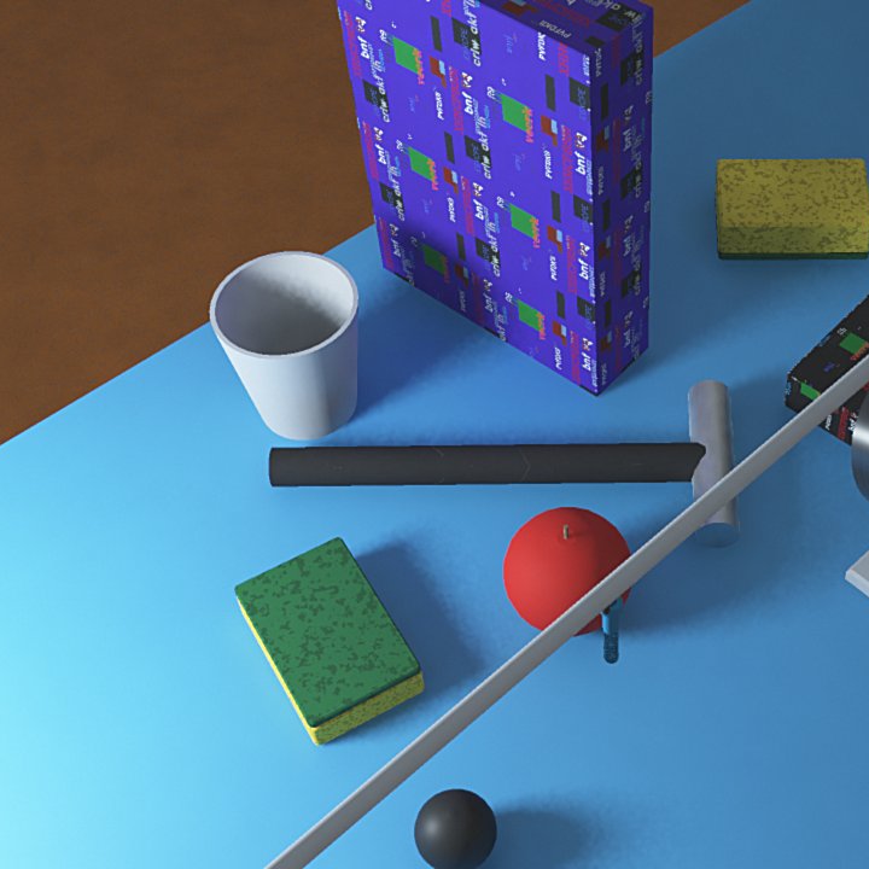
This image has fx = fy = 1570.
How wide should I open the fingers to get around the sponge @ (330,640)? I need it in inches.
The span of the sponge @ (330,640) from edge to edge is 2.7 in.
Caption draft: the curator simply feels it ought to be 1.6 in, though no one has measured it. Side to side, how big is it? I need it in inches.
The width across the sponge @ (330,640) works out to 2.7 in.
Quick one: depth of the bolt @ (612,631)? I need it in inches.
The bolt @ (612,631) sits 19.4 in from the camera.
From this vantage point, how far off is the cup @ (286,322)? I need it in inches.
The camera depth at the cup @ (286,322) is 39.5 in.
